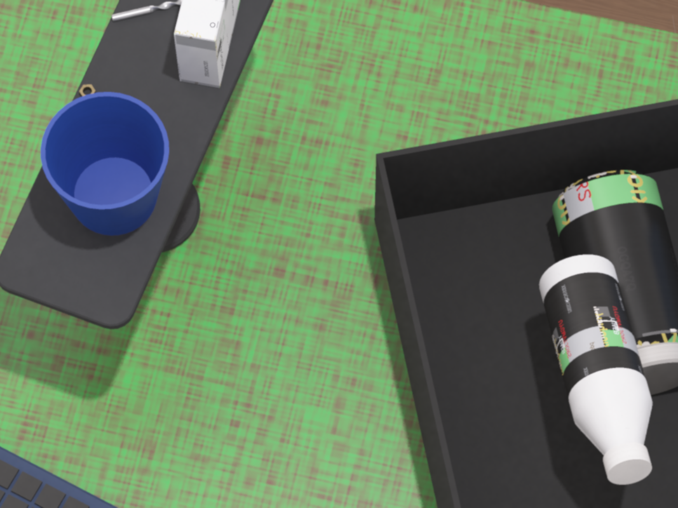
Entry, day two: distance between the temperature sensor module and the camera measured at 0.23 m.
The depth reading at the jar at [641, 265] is 1.95 m.
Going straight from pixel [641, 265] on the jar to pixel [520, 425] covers 0.15 m.
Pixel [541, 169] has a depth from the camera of 2.01 m.
